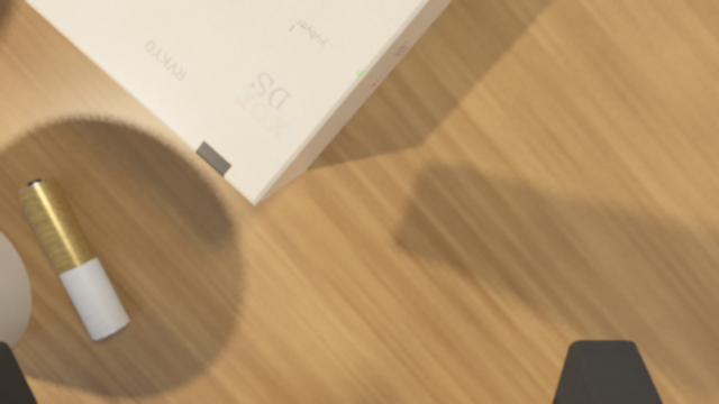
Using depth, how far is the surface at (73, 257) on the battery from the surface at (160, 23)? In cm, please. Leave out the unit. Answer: 7.8
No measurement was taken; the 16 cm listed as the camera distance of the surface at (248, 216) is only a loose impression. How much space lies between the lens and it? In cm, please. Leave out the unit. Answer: 16.1
